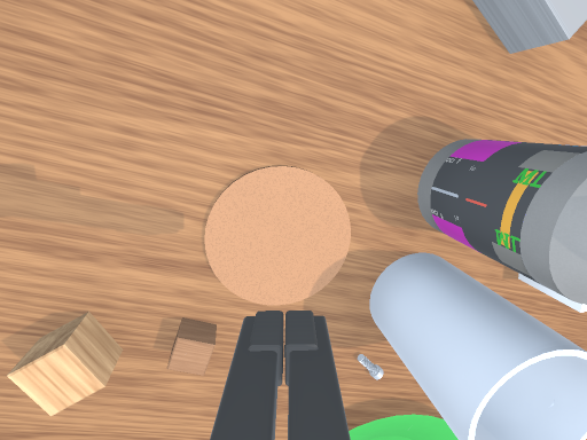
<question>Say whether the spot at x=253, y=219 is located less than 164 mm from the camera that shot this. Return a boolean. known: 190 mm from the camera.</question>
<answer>False</answer>
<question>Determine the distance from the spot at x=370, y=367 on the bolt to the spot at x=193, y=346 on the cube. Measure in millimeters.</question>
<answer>125</answer>
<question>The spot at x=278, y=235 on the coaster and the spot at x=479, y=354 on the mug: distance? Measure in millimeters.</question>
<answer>115</answer>
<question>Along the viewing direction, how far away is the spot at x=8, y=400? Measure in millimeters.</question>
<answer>199</answer>
